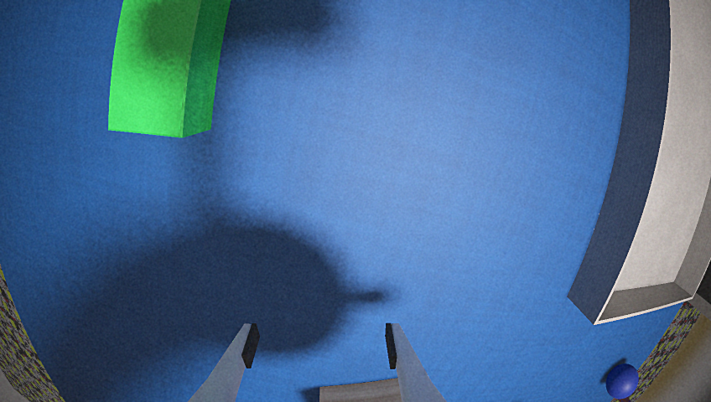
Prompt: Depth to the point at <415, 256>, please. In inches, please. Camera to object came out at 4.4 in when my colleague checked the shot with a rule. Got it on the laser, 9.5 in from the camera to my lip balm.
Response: 4.4 in

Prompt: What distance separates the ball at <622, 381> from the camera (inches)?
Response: 5.5 in

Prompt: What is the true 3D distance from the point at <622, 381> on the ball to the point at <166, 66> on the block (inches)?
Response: 12.4 in

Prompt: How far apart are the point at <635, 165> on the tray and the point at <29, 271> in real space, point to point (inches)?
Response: 12.9 in

